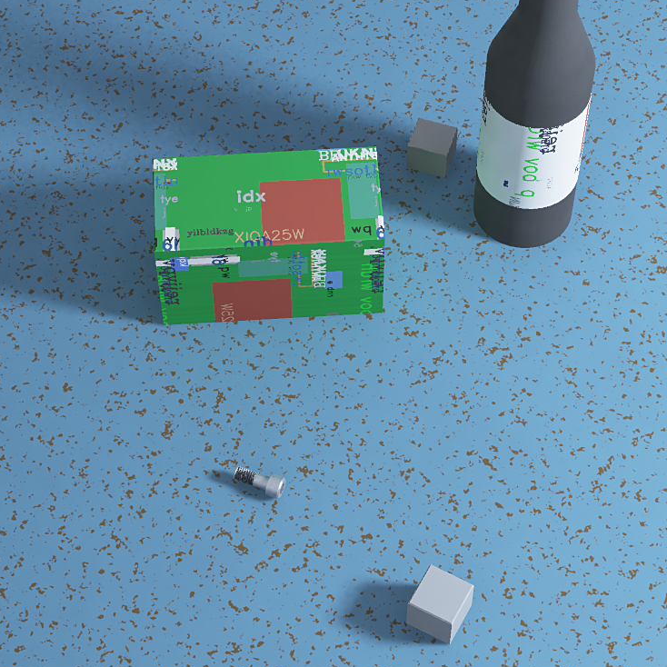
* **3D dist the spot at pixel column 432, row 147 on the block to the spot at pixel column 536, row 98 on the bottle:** 14 centimeters.
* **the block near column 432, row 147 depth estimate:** 125.1 centimeters.
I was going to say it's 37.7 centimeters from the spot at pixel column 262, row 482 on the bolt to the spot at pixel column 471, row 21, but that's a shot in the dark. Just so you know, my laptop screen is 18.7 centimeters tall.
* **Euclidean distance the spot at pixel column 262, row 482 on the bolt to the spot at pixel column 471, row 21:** 36.6 centimeters.
